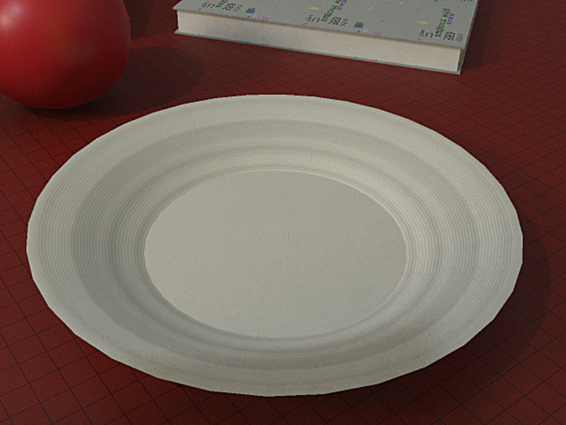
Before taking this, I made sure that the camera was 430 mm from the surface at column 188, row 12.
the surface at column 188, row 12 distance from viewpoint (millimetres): 430
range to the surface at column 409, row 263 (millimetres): 258
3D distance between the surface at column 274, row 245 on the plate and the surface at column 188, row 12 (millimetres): 219
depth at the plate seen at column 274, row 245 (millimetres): 266
